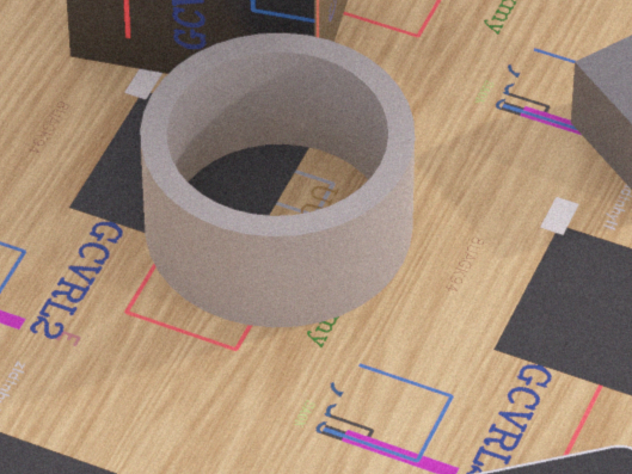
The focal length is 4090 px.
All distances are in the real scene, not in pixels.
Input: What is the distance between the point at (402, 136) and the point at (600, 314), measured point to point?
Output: 0.3 feet
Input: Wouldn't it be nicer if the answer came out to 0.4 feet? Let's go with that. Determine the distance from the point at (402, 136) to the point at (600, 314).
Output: 0.3 feet
